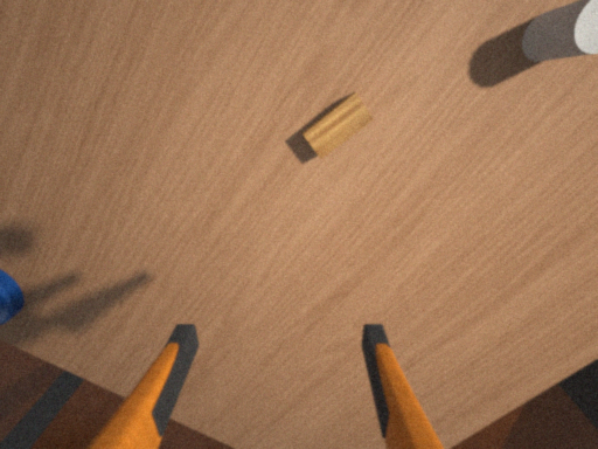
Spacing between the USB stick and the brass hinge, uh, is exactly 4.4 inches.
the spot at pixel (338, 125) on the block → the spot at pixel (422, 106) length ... 3 inches
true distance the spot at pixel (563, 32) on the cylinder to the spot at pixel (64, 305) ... 23 inches
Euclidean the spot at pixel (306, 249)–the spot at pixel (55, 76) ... 12 inches
